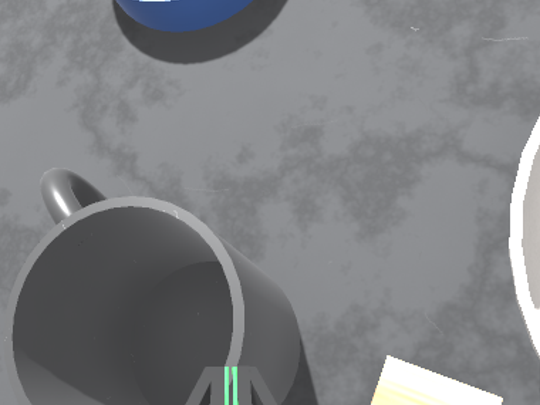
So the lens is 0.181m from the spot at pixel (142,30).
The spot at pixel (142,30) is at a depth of 0.181m.
